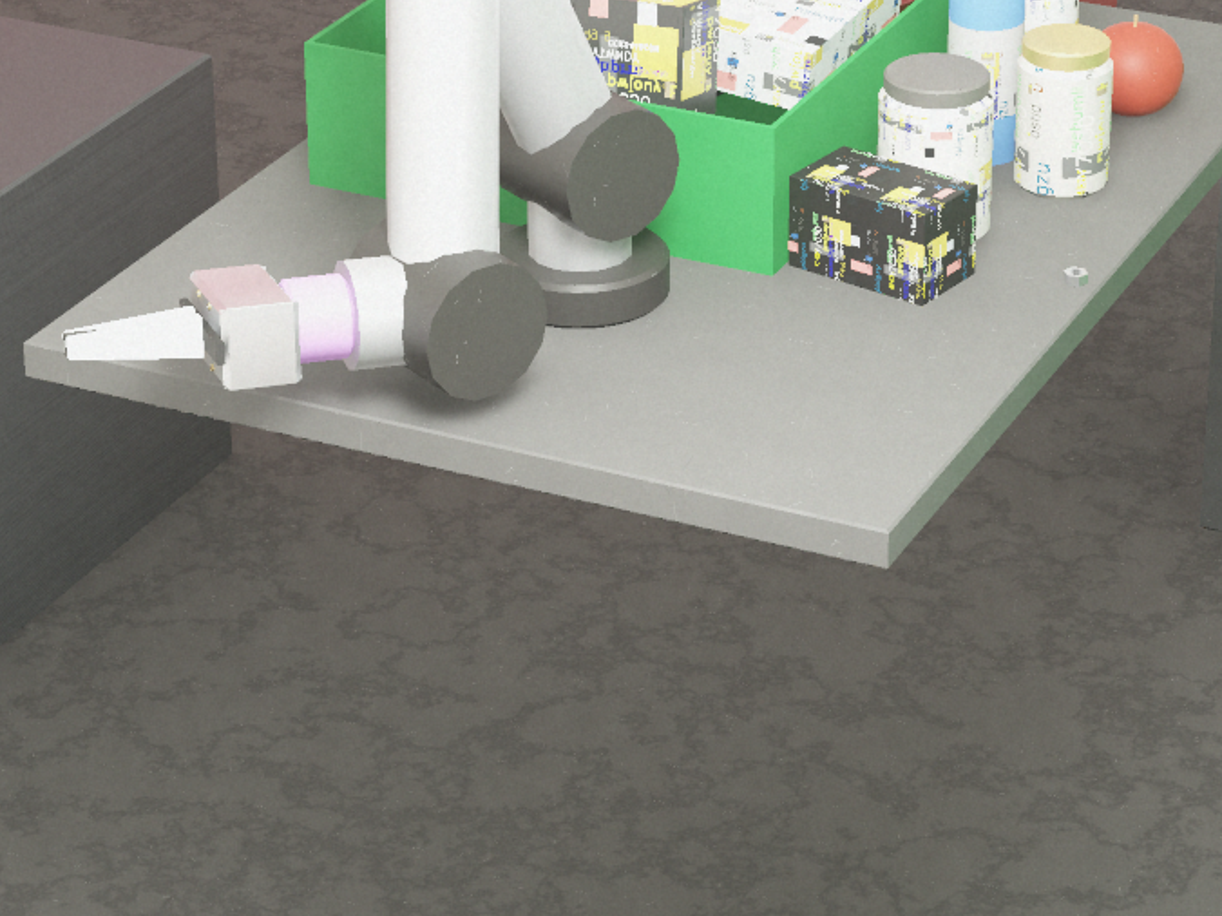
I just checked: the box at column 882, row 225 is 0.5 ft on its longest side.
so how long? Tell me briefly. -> Along its longest axis, the box at column 882, row 225 measures 0.5 ft.
